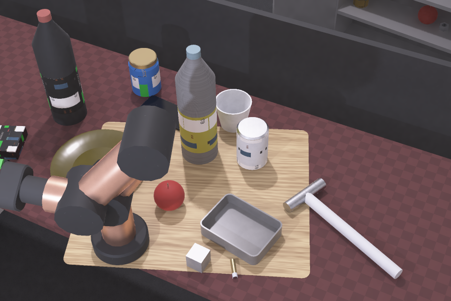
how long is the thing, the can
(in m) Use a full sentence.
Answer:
Along its longest axis, the can measures 0.13 metres.
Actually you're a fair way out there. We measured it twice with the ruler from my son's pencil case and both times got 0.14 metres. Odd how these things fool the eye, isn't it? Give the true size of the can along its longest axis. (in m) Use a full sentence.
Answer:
The overall length of the can works out to 0.14 metres.
